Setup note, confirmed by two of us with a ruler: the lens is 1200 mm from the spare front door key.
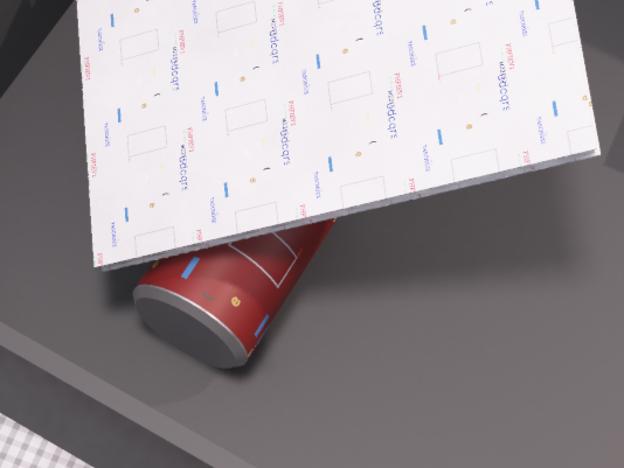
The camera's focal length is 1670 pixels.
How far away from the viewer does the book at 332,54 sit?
It's about 786 mm away.
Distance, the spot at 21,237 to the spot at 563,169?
Straight line: 292 mm.
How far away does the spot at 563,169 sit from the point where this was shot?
Maybe 905 mm.
